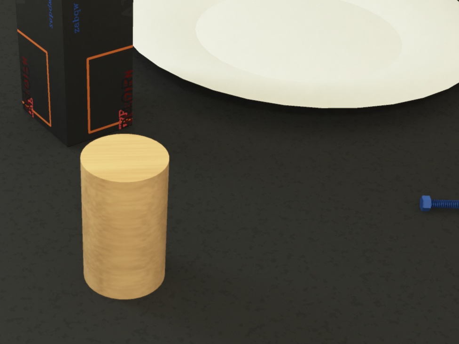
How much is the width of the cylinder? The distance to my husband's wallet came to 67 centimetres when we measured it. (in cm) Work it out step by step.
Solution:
Depth ≈ 35.5 cm
Endpoints: (82, 216), (166, 216)
Apparent size = 166 − 82 = 84 px
Focal length ≈ 920 px
Actual size = depth × apparent size / focal length = 35.5 × 84 / 920 = 3.2 cm
